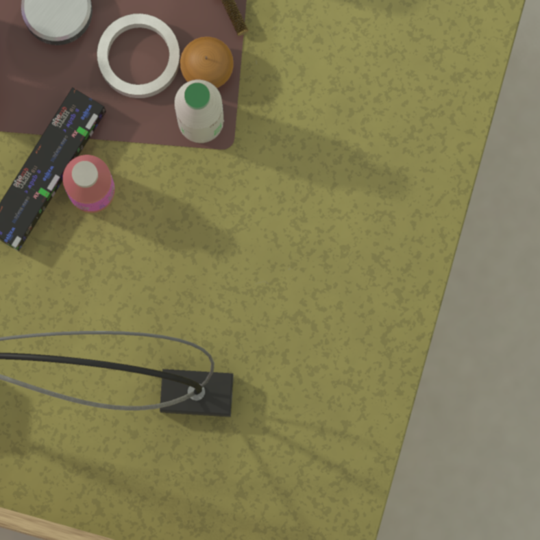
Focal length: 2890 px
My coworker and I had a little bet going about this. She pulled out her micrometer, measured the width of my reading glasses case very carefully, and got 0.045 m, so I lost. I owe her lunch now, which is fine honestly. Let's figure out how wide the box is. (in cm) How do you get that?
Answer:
Depth ≈ 348.0 cm
Edge pixels: (28, 158), (62, 179)
Apparent size = √((62 − 28)² + (179 − 158)²) = 40 px
Actual size = depth × apparent size ÷ focal length = 348.0 × 40 ÷ 2890 = 4.8 cm
